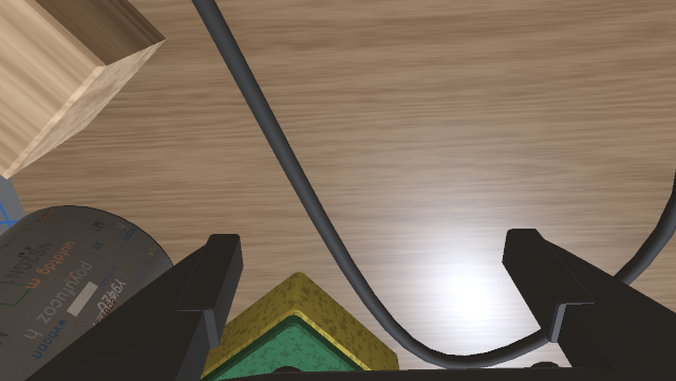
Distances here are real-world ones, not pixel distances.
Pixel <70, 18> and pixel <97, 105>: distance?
Approximately 4 centimeters

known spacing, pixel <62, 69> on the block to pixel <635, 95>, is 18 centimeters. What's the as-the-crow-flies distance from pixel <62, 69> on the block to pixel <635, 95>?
18 centimeters

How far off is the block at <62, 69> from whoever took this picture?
Approximately 11 centimeters

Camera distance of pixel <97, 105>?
Approximately 14.6 centimeters

